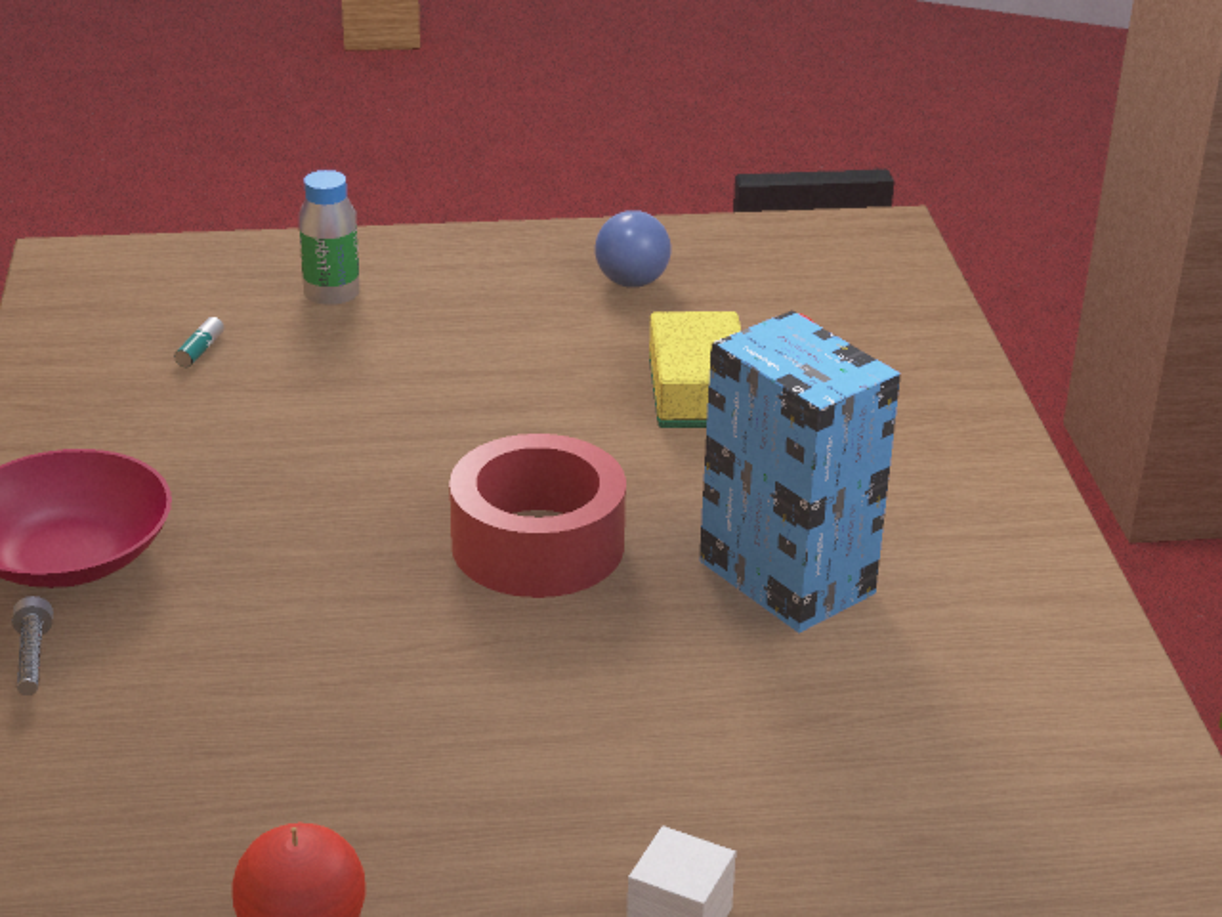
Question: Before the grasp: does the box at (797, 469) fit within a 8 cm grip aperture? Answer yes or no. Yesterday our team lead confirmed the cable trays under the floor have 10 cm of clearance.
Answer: no

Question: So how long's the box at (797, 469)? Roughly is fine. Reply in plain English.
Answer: I'd say 18 cm.

